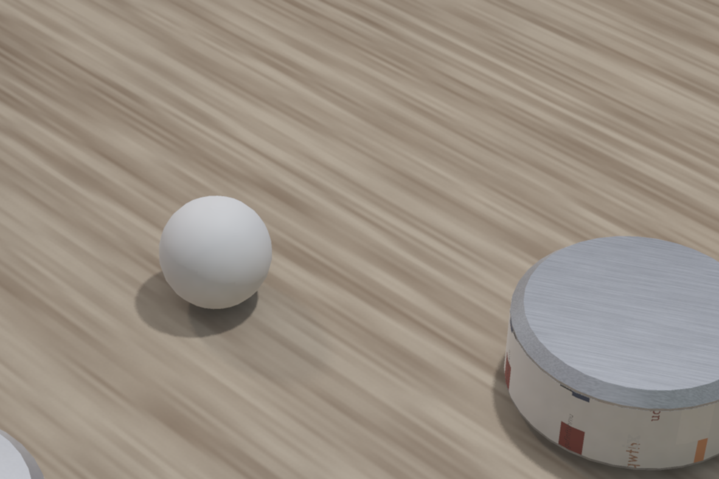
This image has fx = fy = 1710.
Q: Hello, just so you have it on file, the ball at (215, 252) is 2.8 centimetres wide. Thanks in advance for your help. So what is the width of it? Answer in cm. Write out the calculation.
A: Physical size = 2.8 cm, as given
So the width is 2.8 cm.
